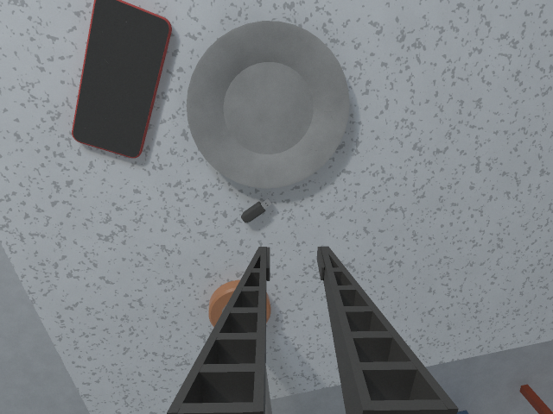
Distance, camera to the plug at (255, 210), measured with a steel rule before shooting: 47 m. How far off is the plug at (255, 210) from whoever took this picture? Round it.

47 m can't be right. It looks like about 47cm.

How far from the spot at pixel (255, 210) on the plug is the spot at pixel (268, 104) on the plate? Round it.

13cm

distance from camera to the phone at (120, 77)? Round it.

39cm

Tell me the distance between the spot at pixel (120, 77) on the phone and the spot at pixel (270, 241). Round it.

27cm

